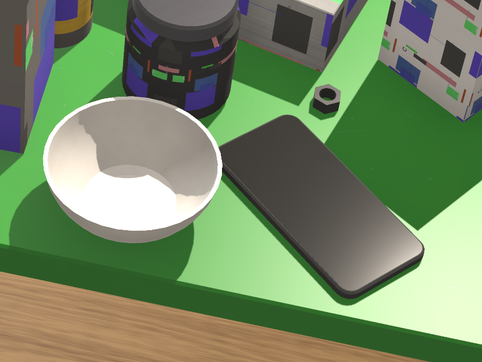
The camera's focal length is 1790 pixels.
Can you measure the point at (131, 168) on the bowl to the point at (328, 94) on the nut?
My estimate is 0.17 m.

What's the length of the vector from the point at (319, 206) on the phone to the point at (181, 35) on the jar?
Approximately 0.15 m.

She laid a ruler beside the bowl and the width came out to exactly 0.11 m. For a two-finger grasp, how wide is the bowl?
No need to estimate: it's 0.11 m.

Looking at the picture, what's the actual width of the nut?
0.02 m wide.

